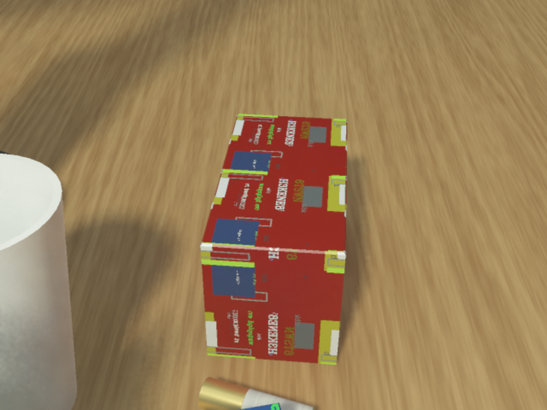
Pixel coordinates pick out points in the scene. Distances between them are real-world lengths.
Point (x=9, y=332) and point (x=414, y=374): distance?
18.4 centimetres
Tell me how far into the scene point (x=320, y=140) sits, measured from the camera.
38.2 centimetres
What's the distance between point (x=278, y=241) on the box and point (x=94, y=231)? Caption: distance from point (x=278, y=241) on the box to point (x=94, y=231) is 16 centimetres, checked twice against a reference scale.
16 centimetres
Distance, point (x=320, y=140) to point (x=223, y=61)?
27.3 centimetres
